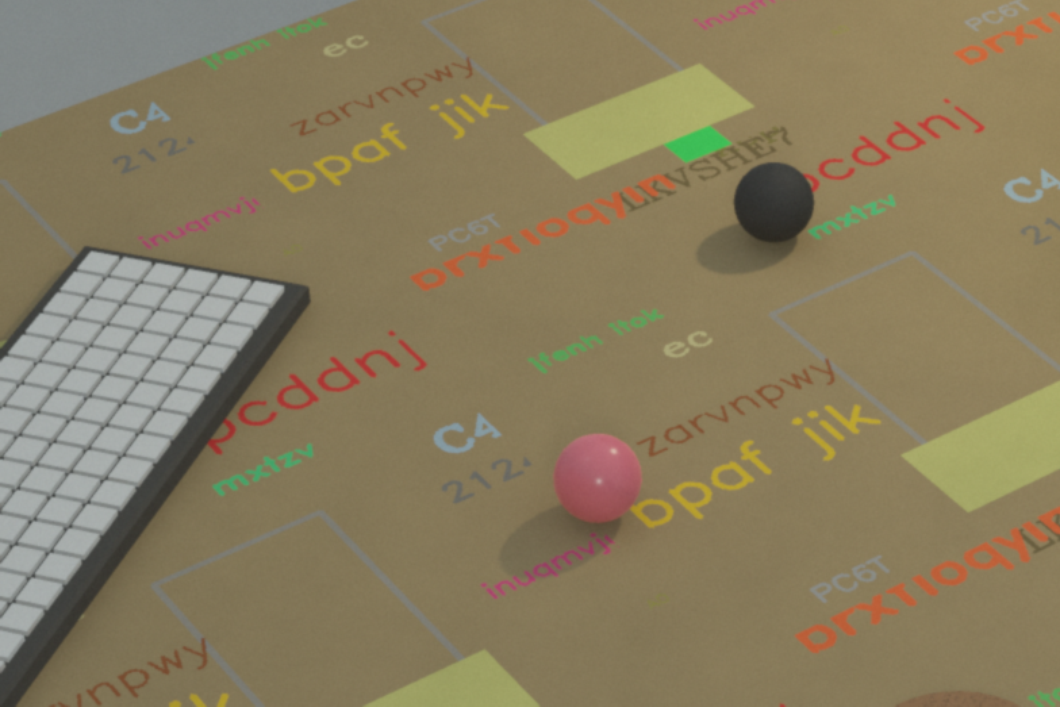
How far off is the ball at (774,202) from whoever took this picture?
approx. 2.07 meters
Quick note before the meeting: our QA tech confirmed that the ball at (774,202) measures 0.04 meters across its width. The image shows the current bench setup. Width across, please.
0.04 meters
